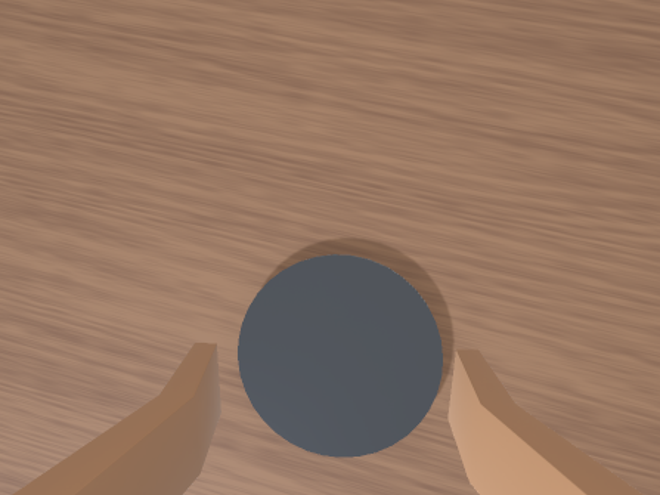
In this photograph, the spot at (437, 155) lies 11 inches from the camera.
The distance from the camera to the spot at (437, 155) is 11 inches.
